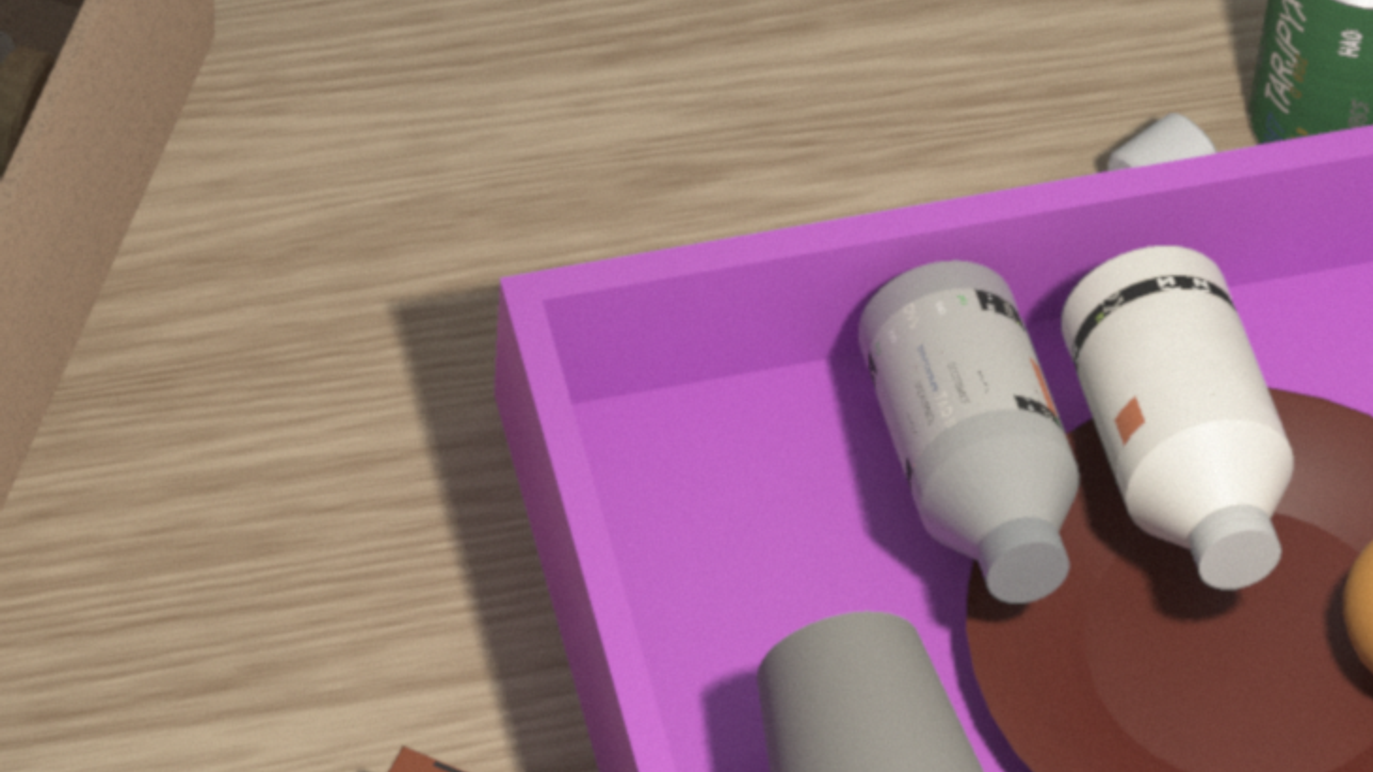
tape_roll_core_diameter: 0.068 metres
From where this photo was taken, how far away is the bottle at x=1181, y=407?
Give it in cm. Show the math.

Physical size ≈ 6.2 cm
Endpoints: (1105, 450), (1267, 388)
Size in pixels = √((1267 - 1105)² + (450 - 388)²) = 173 px
Focal length ≈ 8180 px
Distance from the camera = focal length · physical size / size in pixels = 8180 · 6.2 / 173 = 293.2 cm
